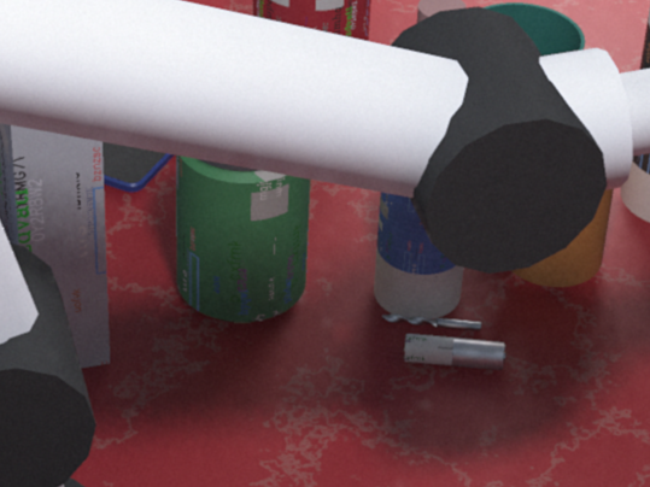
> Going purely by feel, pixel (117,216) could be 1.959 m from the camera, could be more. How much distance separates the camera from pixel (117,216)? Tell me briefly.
The depth of pixel (117,216) is 1.479 m.
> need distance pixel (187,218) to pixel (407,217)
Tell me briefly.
Measured in 3D, the distance from pixel (187,218) to pixel (407,217) is 0.143 m.
